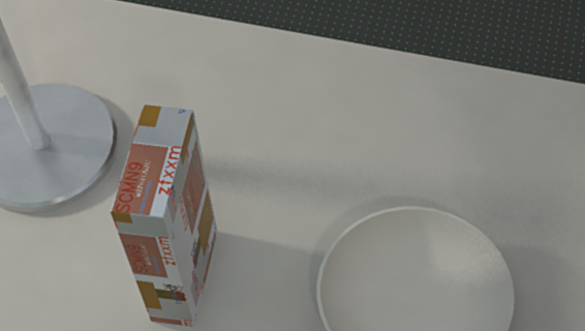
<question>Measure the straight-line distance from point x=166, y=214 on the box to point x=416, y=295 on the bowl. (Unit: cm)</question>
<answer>24.7</answer>
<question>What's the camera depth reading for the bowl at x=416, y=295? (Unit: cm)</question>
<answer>80.9</answer>
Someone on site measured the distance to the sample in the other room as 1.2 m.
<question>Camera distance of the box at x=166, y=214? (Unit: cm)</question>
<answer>66.8</answer>
